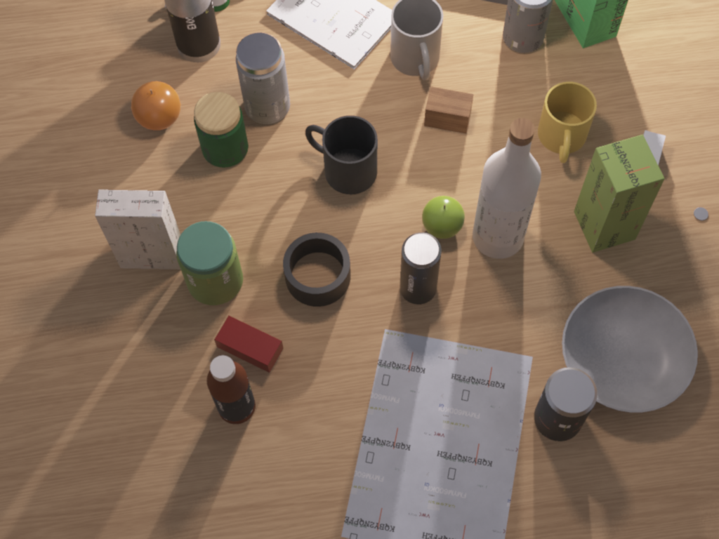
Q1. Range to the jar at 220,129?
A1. about 5.4 feet

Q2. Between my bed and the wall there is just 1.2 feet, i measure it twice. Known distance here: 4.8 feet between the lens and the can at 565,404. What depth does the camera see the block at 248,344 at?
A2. about 5.2 feet

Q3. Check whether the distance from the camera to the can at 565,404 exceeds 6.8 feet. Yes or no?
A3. no

